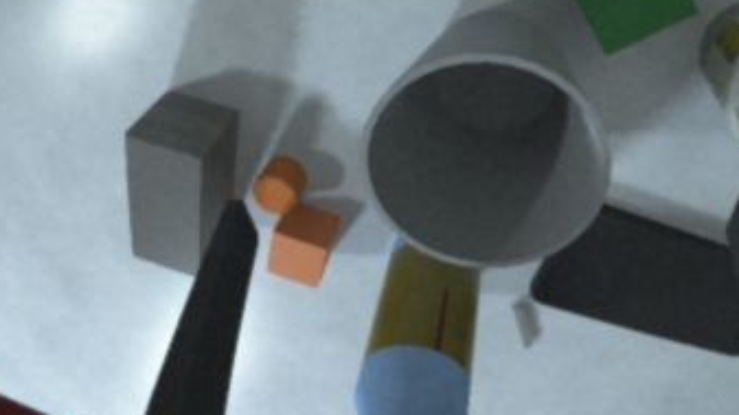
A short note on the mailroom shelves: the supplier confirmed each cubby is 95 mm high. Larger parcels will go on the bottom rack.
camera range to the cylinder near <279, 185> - 331 mm
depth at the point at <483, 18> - 257 mm
